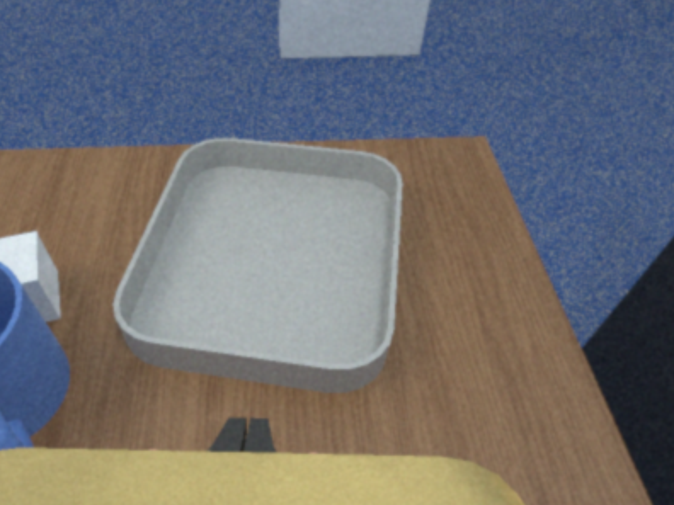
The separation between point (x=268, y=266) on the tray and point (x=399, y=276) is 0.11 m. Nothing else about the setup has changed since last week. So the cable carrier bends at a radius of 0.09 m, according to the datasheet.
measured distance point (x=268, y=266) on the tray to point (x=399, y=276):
0.11 m
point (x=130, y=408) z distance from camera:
0.34 m
